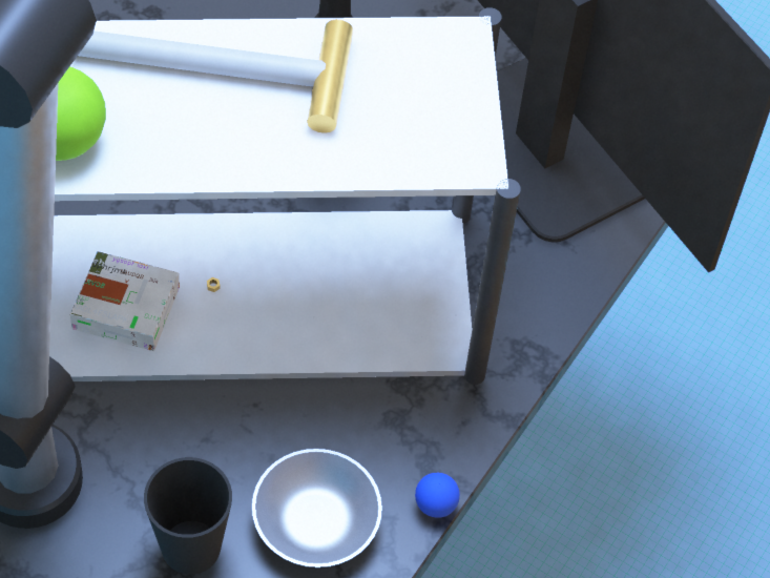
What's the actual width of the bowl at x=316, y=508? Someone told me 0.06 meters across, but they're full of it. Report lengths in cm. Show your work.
Distance ≈ 191.5 cm
Edges: (252, 507), (380, 507)
Span in pixels = 380 − 252 = 128 px
Focal length ≈ 2010 px
Actual span = distance × span in pixels ÷ focal length = 191.5 × 128 ÷ 2010 = 12.2 cm
